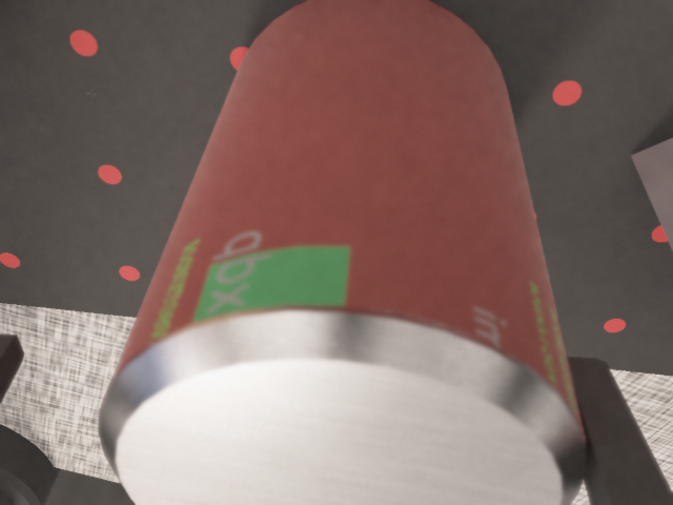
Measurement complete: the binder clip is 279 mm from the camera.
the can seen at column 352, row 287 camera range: 81 mm
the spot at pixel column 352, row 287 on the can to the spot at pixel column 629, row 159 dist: 133 mm
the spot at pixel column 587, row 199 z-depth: 193 mm
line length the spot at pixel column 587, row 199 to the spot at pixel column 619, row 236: 19 mm
